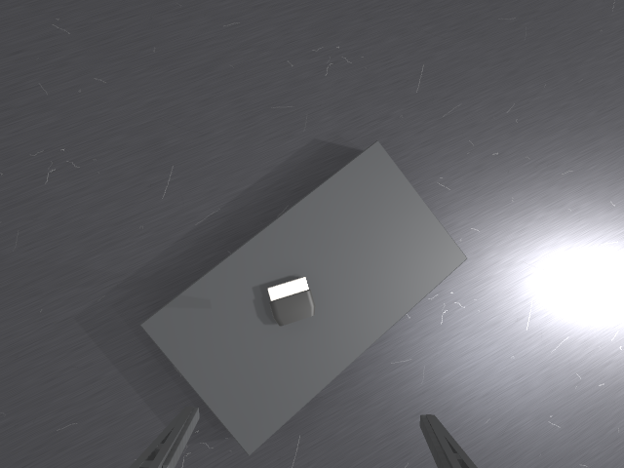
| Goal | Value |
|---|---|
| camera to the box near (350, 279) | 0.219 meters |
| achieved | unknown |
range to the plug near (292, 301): 0.252 meters
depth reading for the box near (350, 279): 0.269 meters
